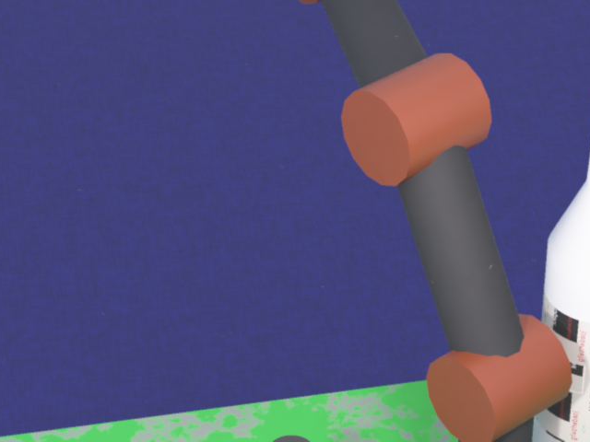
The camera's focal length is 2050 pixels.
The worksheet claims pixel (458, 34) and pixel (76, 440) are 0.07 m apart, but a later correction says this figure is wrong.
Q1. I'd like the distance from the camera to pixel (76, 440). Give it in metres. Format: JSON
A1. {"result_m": 1.5}

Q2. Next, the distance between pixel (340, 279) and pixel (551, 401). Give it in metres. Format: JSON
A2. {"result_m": 1.45}

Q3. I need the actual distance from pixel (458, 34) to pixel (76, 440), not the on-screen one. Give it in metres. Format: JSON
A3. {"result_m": 1.94}

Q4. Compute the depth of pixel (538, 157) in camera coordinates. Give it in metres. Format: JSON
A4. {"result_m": 3.04}

